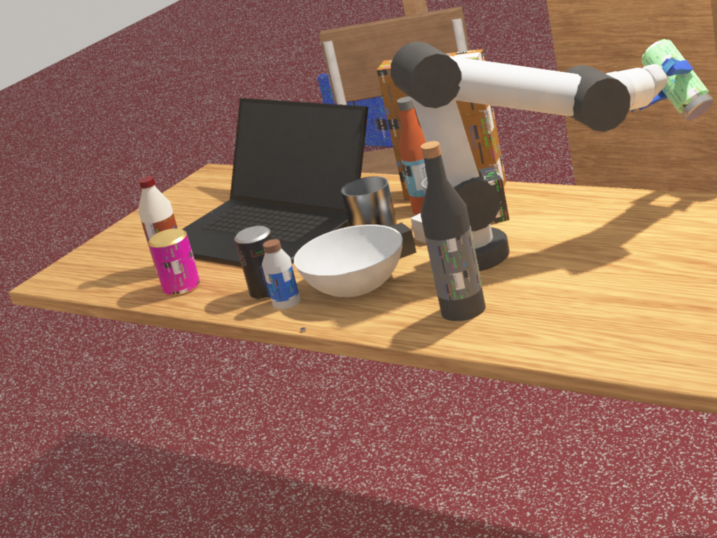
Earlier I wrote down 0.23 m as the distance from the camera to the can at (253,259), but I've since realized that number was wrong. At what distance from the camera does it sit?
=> Roughly 2.52 m.
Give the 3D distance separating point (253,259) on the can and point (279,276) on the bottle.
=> Roughly 0.07 m.
